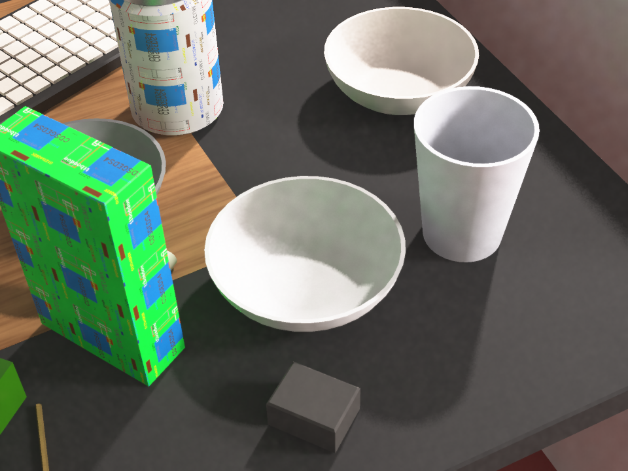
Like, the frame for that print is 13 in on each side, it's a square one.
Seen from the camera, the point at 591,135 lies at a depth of 37.8 in.
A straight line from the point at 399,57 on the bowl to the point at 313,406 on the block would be 15.2 in long.
